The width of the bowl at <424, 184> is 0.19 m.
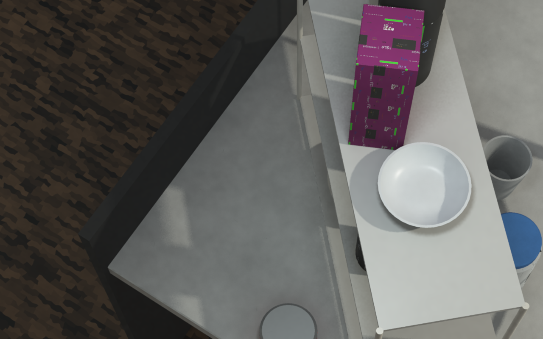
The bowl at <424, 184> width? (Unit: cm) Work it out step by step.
True size: about 19.0 cm (your figure)
So the width is 19.0 cm.
